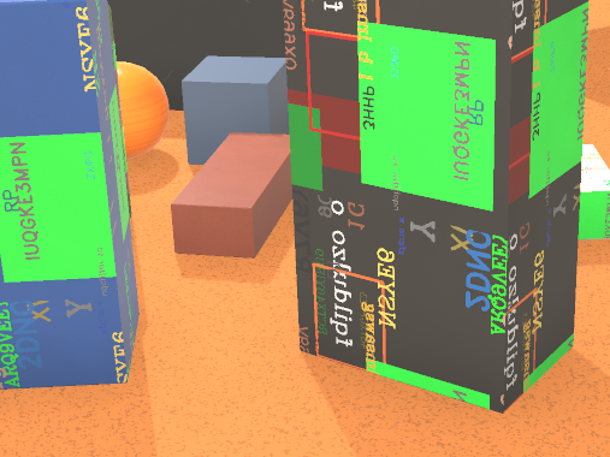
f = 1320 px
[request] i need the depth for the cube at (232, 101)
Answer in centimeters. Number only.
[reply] 75
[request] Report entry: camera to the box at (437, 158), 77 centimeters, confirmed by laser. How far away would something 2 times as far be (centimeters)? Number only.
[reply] 154
